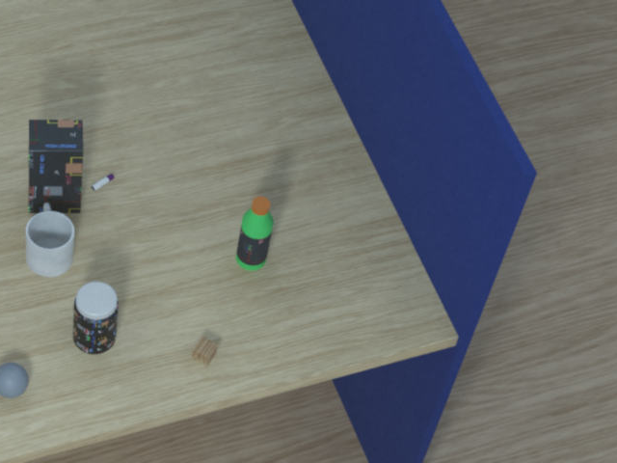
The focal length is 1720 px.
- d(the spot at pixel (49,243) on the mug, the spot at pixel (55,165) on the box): 0.15 metres
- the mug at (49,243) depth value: 2.91 metres
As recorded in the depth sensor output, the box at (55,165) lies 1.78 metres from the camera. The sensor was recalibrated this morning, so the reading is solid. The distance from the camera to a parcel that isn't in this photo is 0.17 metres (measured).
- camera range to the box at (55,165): 1.78 metres
